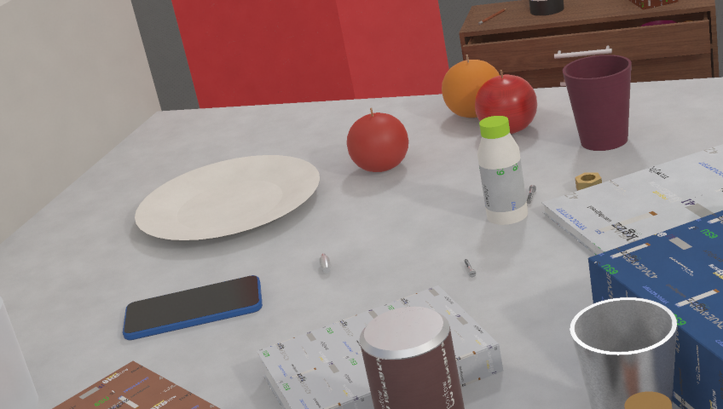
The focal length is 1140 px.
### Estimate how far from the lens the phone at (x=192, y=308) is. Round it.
1.15 m

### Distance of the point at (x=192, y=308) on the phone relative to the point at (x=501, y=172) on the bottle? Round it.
0.34 m

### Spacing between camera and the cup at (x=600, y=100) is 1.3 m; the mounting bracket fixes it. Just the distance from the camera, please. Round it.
1.3 m

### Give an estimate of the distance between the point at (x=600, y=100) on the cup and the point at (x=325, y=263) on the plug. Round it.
0.38 m

